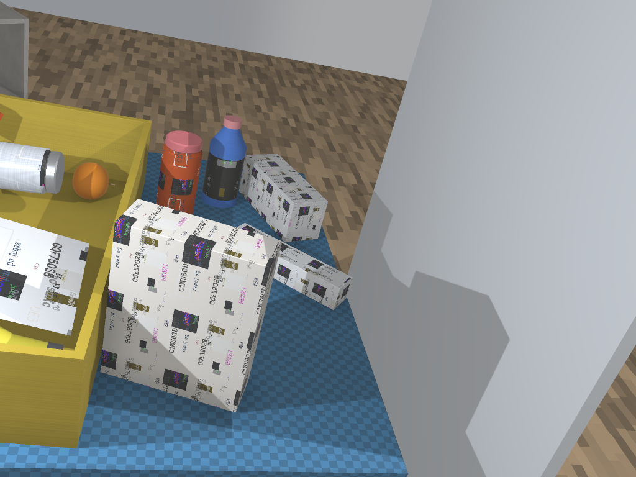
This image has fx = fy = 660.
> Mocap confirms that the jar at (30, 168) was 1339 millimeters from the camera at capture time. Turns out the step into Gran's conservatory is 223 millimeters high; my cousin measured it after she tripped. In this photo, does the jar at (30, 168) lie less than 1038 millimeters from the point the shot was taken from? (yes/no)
no
